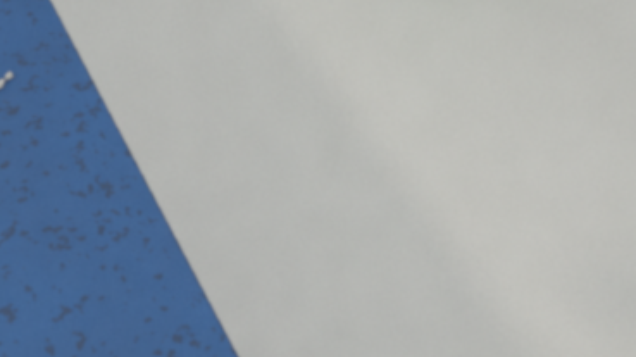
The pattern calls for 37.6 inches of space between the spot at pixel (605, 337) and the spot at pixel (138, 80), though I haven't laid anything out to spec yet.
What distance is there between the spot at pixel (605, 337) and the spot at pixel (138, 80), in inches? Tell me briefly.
From the spot at pixel (605, 337) to the spot at pixel (138, 80) it is 48.5 inches.

